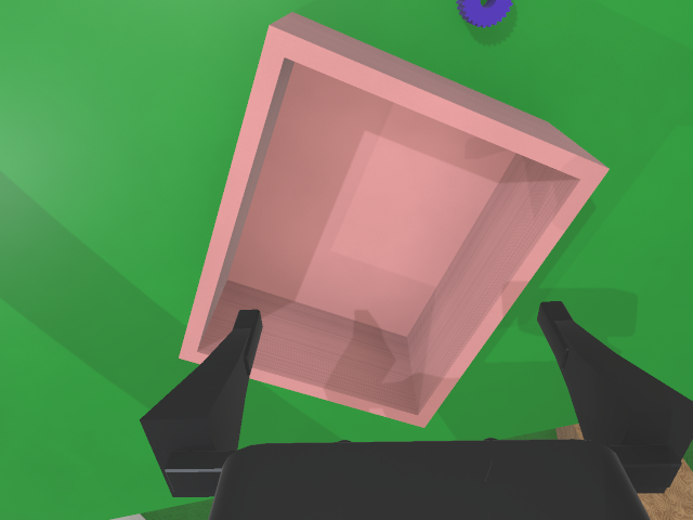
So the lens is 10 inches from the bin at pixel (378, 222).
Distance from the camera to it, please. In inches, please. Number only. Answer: 10
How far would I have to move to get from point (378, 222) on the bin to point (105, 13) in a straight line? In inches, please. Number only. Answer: 6.3
